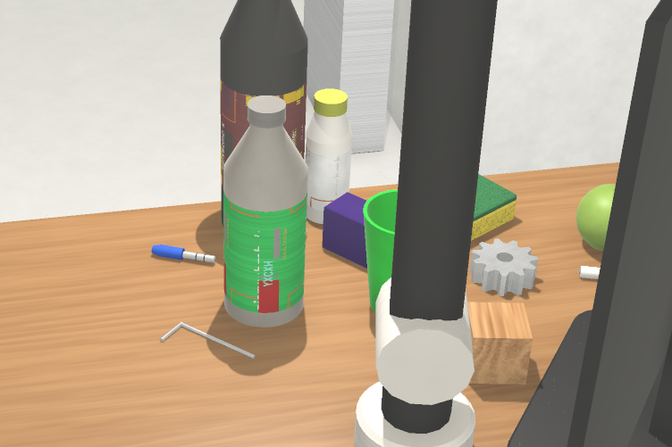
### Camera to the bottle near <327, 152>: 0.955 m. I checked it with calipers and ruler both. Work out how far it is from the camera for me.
0.955 m.

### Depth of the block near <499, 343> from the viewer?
Roughly 0.822 m.

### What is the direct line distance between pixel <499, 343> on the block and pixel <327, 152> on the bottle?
Roughly 0.215 m.

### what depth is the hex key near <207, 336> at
Roughly 0.866 m.

